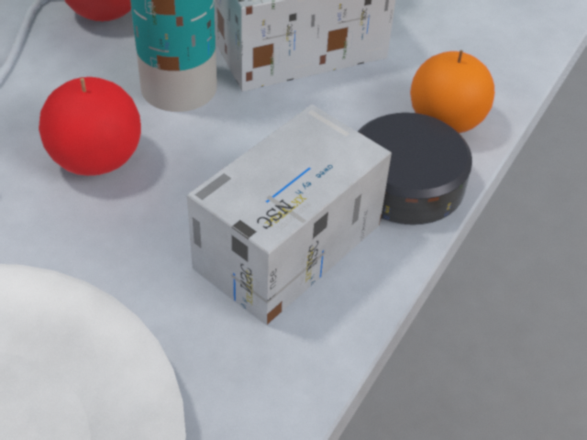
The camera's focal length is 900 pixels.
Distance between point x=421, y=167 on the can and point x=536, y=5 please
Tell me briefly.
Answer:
It's about 0.28m.
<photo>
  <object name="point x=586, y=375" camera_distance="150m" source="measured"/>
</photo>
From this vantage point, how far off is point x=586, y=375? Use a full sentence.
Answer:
Roughly 1.551m. The 150m figure must have the wrong number or unit.
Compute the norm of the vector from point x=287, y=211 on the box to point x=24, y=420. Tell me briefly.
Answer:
0.192m
